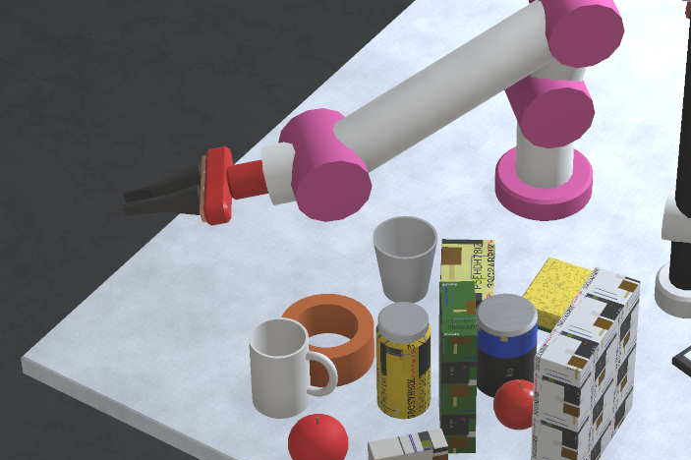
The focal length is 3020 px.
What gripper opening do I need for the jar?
Around 0.2 feet
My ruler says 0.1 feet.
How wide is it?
0.1 feet
